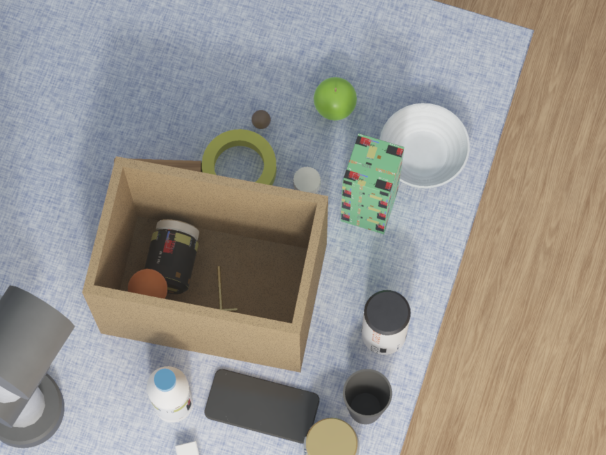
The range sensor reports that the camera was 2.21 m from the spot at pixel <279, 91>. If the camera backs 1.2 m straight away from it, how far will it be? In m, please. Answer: 3.41 m
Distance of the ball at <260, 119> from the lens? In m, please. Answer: 2.17 m
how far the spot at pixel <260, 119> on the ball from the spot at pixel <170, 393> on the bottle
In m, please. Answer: 0.39 m
